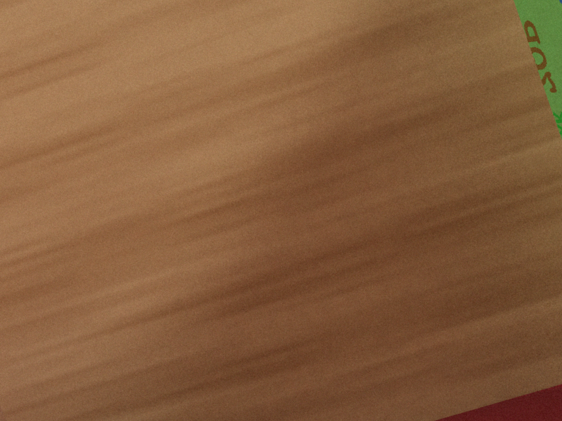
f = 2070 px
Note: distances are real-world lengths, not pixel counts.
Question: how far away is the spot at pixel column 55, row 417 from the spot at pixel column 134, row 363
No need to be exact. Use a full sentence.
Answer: Going straight from the spot at pixel column 134, row 363 to the spot at pixel column 55, row 417 covers 3 centimetres.

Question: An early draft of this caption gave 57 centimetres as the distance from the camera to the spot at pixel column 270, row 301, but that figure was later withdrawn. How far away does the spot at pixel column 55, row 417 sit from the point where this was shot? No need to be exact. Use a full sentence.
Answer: The spot at pixel column 55, row 417 sits 56 centimetres from the camera.

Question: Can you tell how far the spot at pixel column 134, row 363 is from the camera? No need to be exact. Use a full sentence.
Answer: In camera coordinates, the spot at pixel column 134, row 363 has a depth of 55 centimetres.

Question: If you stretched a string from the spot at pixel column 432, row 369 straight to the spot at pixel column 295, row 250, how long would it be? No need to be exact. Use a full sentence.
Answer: A straight line from the spot at pixel column 432, row 369 to the spot at pixel column 295, row 250 would be 5 centimetres long.

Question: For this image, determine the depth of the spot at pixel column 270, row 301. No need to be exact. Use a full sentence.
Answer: Seen from the camera, the spot at pixel column 270, row 301 lies at a depth of 54 centimetres.

